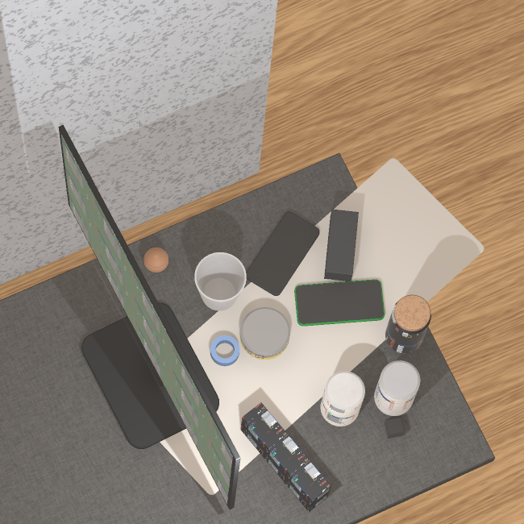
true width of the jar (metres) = 0.06
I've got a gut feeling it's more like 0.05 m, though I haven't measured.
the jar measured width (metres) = 0.06
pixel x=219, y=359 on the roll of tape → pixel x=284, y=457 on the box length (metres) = 0.23
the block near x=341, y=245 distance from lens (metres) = 3.89
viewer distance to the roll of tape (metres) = 3.86
